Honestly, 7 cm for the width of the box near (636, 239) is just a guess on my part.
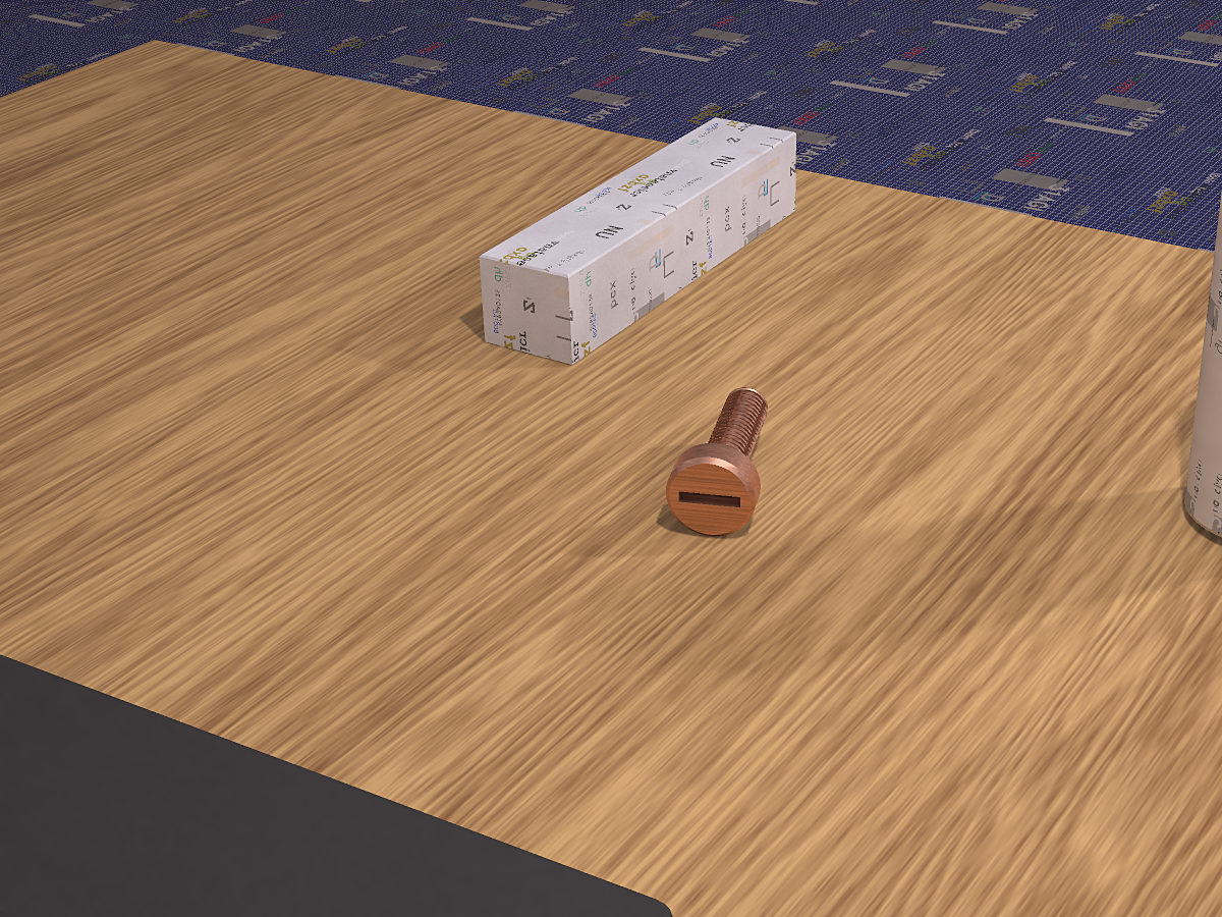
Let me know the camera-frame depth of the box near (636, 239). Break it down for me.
Physical size ≈ 5.7 cm
Opposite edges: (607, 180), (673, 294)
Size in the image = √((673 - 607)² + (294 - 180)²) = 132 px
Focal length ≈ 2020 px
Distance from the camera = focal length × physical size / size in the image = 2020 × 5.7 / 132 = 87.2 cm
